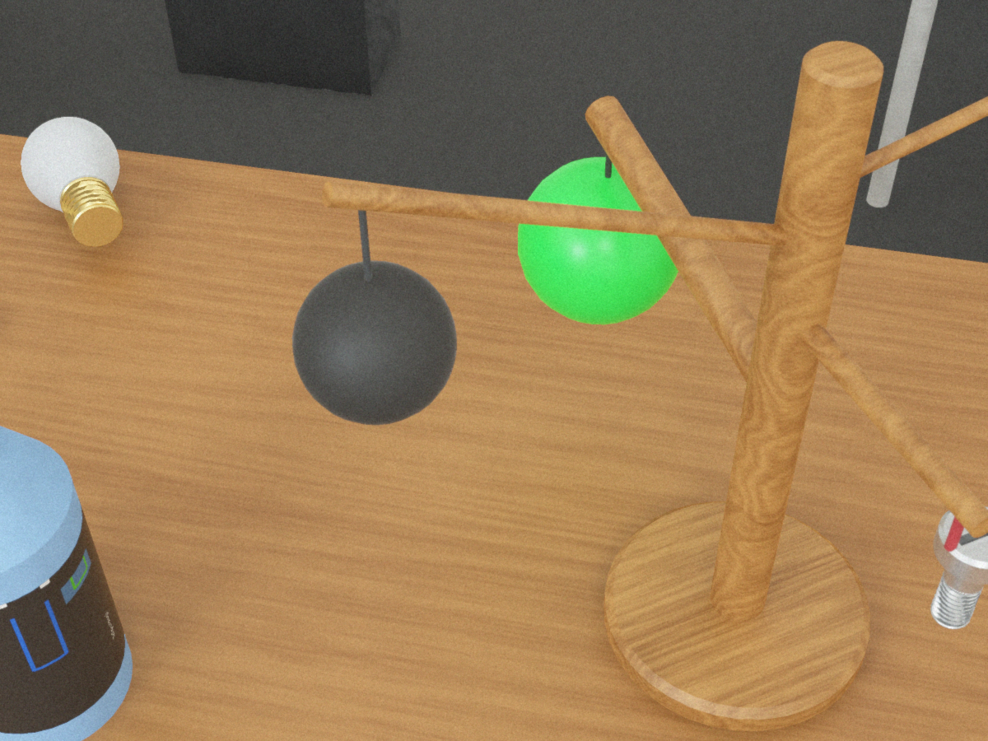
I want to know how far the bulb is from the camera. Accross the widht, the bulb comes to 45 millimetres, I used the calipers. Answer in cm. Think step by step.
Physical span = 4.5 cm (given)
Opposite edges: (51, 207), (114, 147)
Span in pixels = sqrt((114 - 51)^2 + (207 - 147)^2) = 87 px
Focal length: about 1400 px
Depth = focal length * physical span / span in pixels = 1400 * 4.5 / 87 = 72.4 cm
